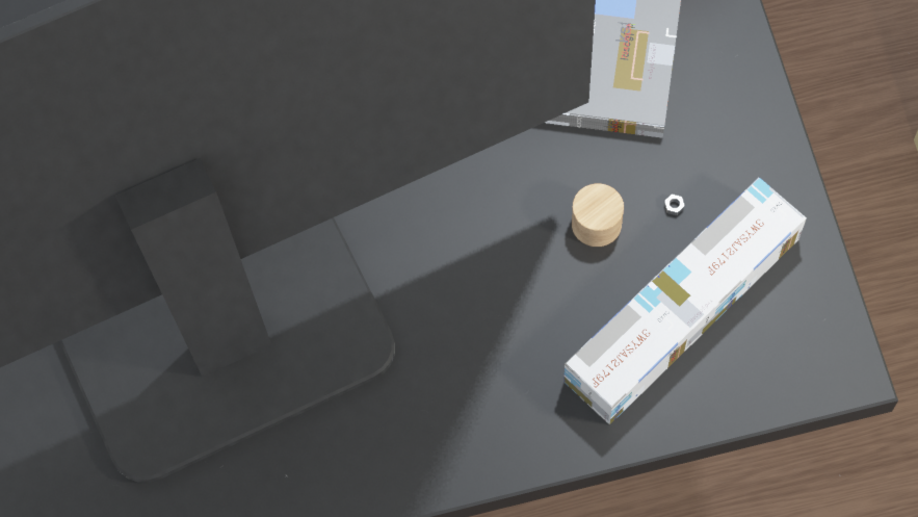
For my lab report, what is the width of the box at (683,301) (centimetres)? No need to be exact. 5 cm
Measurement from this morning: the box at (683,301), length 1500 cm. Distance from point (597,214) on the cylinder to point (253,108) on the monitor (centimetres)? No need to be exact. 35 cm
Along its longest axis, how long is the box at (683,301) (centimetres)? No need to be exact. About 21 cm, going by the photo. Is 1500 cm a typo?
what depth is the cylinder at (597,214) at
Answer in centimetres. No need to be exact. 142 cm
